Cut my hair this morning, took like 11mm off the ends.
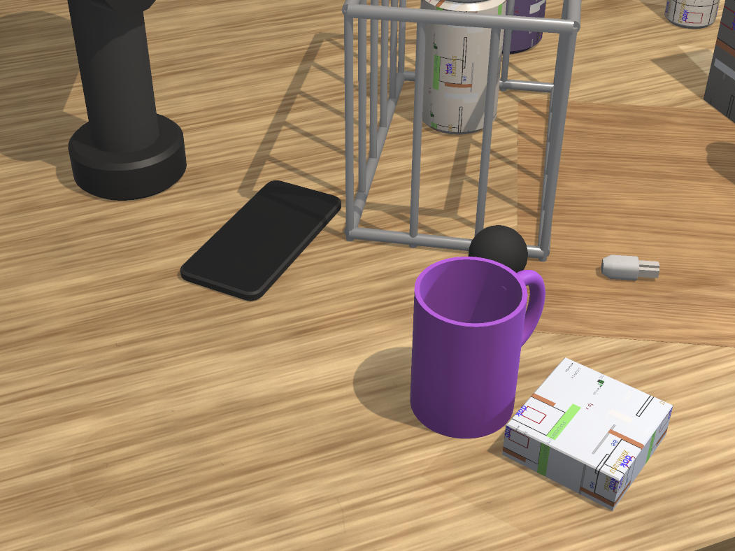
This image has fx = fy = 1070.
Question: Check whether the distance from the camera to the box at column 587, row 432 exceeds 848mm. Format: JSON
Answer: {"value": false}

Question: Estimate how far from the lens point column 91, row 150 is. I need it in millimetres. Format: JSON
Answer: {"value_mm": 863}

